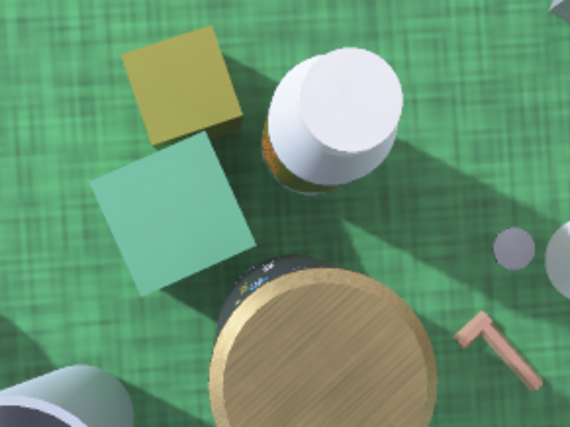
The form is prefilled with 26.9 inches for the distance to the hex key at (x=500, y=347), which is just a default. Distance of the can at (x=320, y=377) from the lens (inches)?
8.1

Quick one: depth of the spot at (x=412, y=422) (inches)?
8.1

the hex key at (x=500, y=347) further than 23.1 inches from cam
no

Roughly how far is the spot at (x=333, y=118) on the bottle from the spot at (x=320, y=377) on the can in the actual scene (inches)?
2.9

